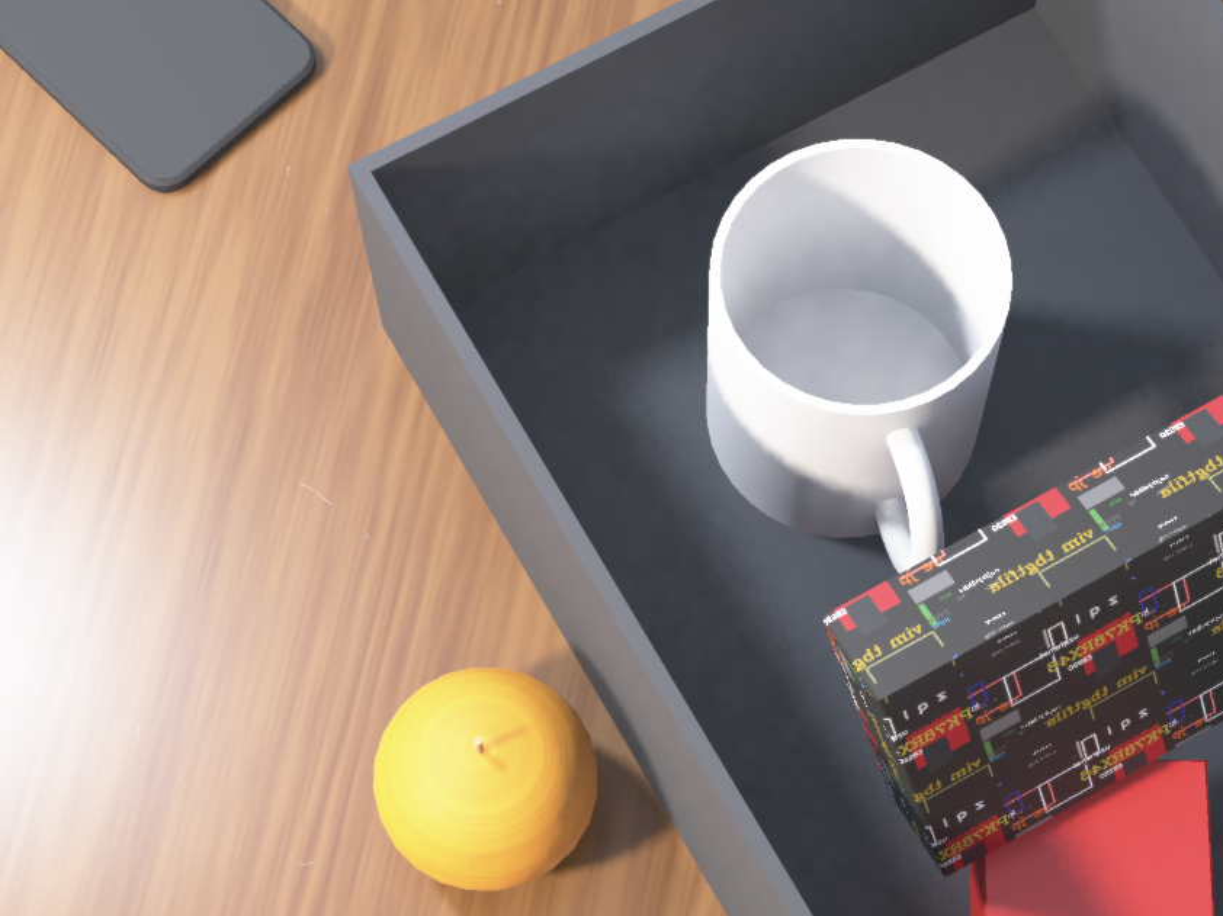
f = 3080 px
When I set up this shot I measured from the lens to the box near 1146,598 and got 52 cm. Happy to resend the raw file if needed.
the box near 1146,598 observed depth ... 52 cm
